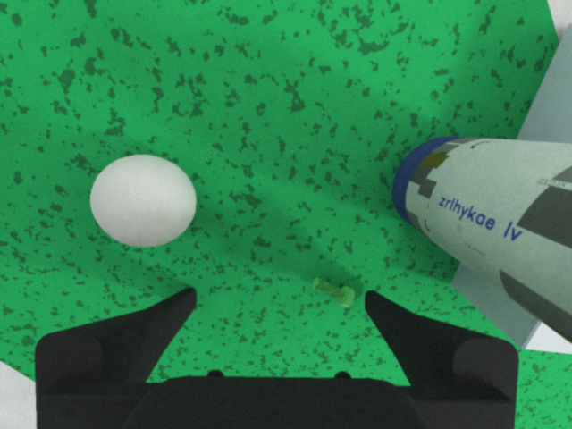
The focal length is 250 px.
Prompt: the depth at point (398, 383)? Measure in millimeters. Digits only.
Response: 185

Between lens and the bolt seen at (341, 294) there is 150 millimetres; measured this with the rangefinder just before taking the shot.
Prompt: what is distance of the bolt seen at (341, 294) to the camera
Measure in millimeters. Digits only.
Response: 150

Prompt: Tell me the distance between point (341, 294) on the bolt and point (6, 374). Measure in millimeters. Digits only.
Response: 231

